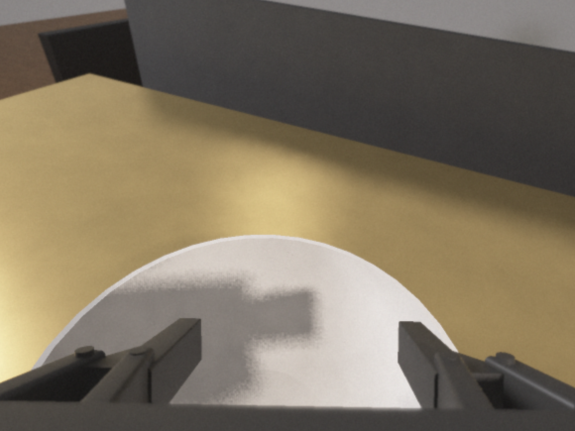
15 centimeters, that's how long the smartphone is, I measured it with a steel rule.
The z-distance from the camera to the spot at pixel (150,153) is 42 centimeters.
